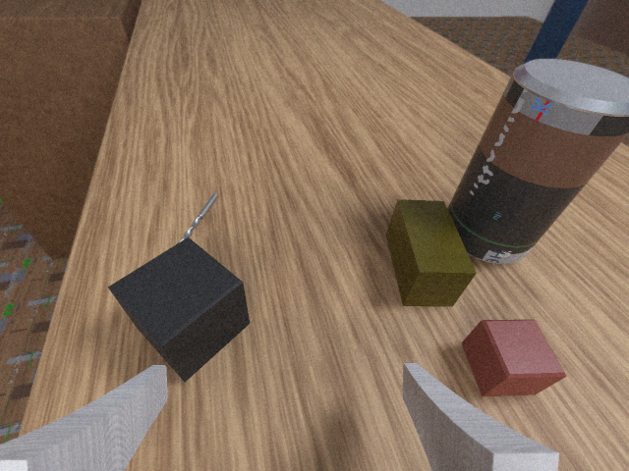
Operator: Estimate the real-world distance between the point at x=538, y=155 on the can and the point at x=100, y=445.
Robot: approximately 22.7cm
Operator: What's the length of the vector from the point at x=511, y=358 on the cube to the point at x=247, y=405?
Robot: approximately 13.4cm
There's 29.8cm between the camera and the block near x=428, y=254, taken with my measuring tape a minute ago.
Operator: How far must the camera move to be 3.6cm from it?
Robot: 26.2cm
